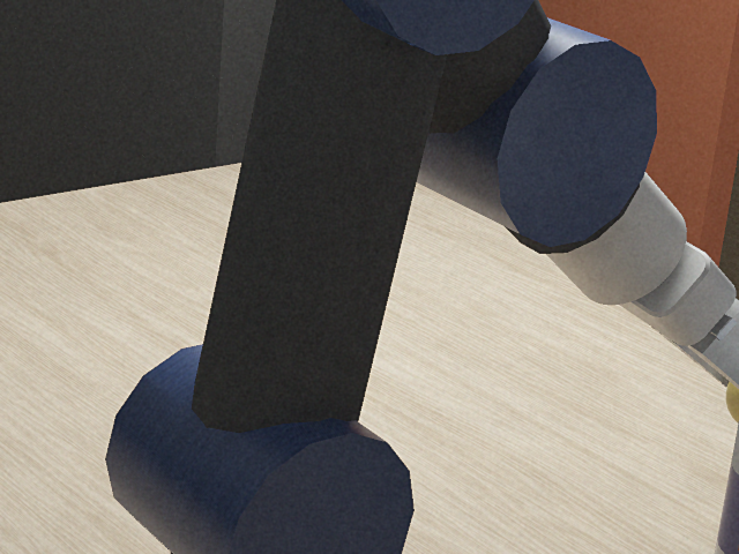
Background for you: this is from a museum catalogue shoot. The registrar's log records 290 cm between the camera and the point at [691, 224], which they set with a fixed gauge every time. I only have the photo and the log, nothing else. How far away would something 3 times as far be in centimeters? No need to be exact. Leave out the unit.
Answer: 870
